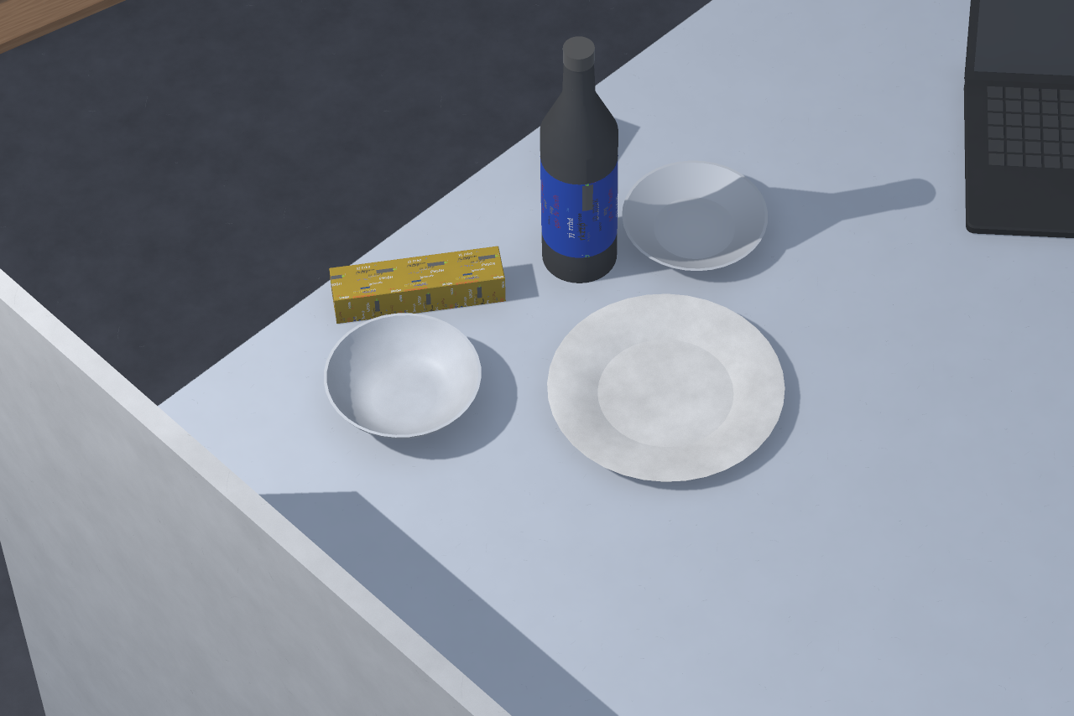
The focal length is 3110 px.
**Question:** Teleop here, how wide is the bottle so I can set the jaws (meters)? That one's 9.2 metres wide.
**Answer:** 9.2 metres can't be right. It looks like about 0.07 metres.

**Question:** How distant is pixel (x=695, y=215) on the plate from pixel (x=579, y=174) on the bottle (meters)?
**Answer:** Around 0.22 metres

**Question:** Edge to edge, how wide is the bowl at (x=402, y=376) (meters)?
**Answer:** Around 0.15 metres

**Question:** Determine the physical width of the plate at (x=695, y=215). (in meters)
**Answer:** Around 0.15 metres

